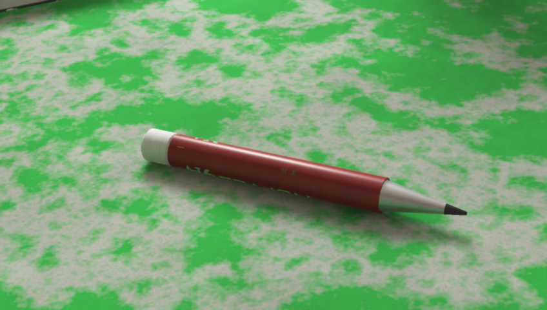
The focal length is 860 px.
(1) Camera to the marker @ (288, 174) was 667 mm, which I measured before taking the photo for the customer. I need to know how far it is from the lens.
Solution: 667 mm
